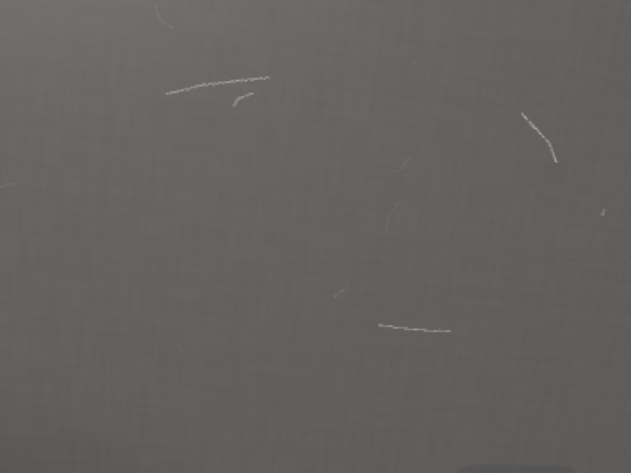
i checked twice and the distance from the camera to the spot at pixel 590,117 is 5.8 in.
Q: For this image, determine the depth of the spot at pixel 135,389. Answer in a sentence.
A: Measured from the camera, the spot at pixel 135,389 is 6.1 in away.
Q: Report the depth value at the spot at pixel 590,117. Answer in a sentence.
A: The camera sees the spot at pixel 590,117 at a depth of 5.8 in.
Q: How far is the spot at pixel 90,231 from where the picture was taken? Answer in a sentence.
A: Relative to the camera, the spot at pixel 90,231 sits at a depth of 5.8 in.
